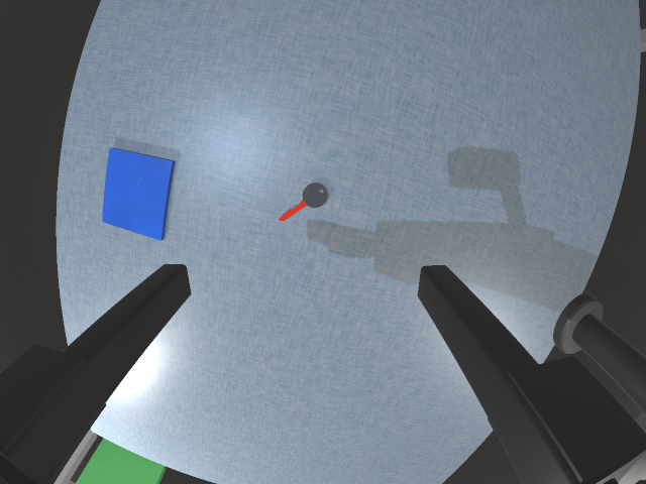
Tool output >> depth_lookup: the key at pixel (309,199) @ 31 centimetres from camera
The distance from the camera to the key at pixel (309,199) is 31 centimetres.
